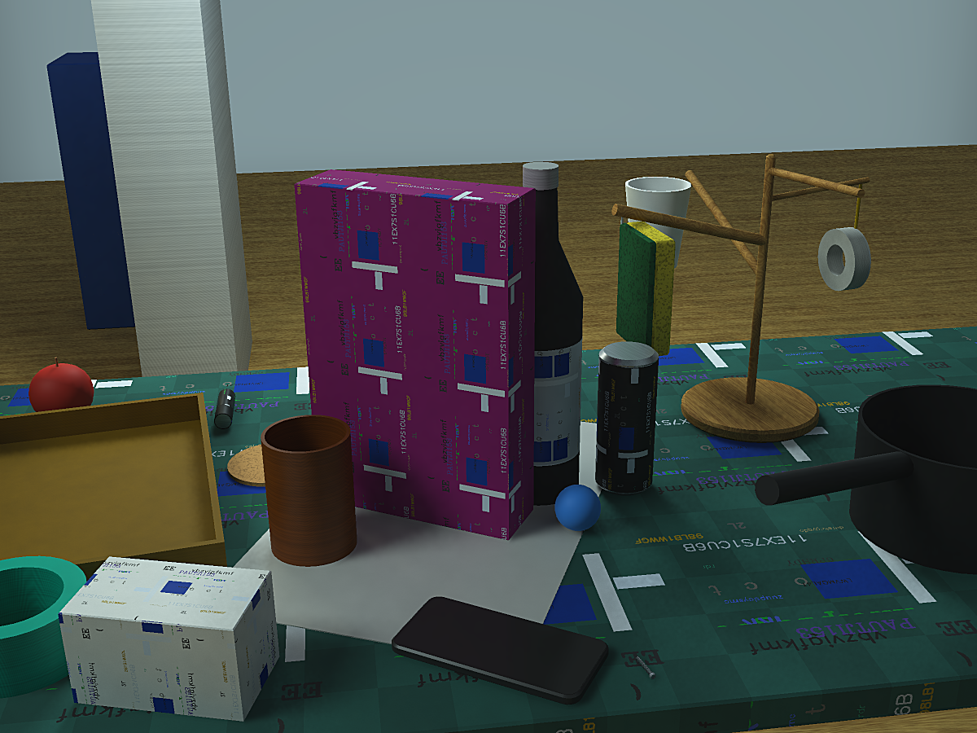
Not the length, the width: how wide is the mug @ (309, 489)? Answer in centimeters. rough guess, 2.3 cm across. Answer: 7 cm
